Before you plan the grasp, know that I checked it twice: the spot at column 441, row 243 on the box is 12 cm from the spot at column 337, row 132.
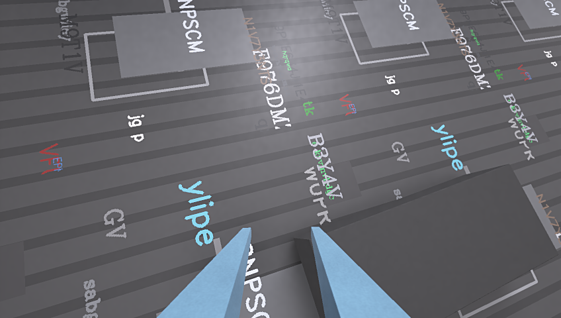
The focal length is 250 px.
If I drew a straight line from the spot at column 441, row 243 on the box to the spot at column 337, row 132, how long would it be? 12 cm.
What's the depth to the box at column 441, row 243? 17.5 cm.
